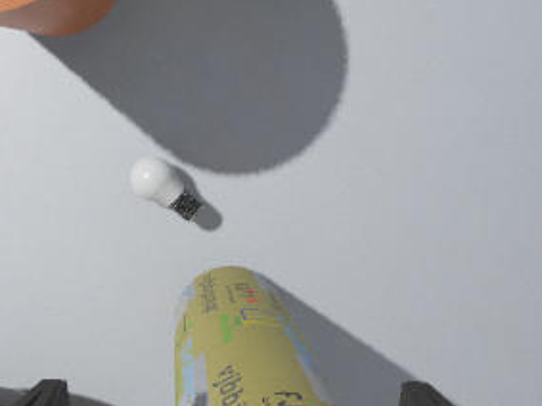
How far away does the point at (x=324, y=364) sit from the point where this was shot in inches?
10
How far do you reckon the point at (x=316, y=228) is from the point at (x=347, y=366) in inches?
3
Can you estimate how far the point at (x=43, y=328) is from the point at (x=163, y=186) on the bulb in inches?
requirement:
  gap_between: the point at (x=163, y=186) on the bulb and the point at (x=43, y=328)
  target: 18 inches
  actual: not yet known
3.7
